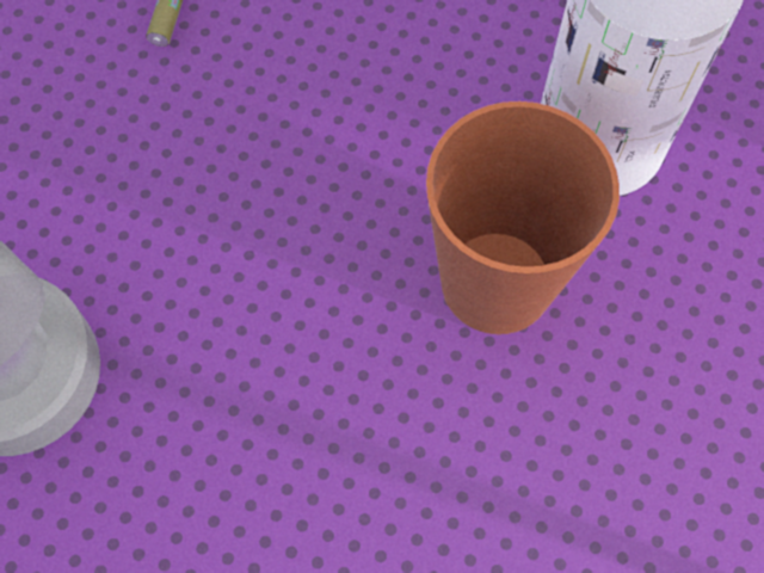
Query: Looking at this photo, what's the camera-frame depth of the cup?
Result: Approx. 57.2 cm
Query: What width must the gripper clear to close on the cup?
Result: Approx. 8.5 cm
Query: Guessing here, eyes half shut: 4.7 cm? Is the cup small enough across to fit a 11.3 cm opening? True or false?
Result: True
